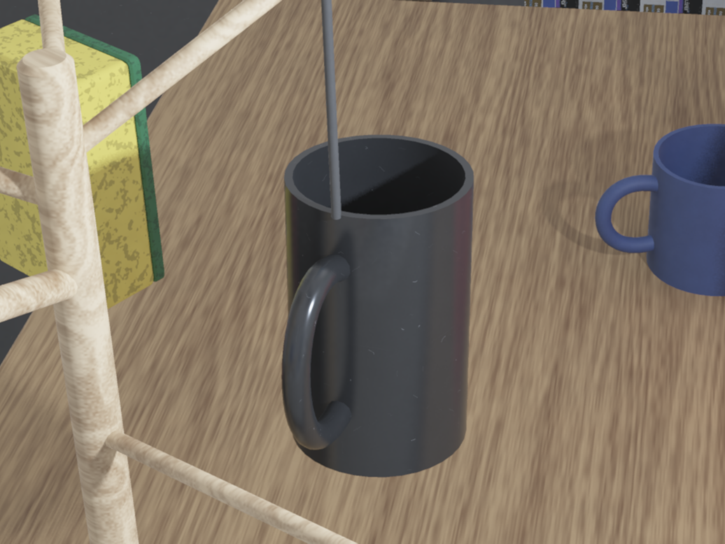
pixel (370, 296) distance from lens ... 24 in
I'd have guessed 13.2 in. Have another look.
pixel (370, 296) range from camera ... 24 in
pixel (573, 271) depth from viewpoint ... 43.1 in
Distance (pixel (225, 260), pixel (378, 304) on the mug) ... 20.3 in
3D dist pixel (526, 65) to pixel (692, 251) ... 12.9 in
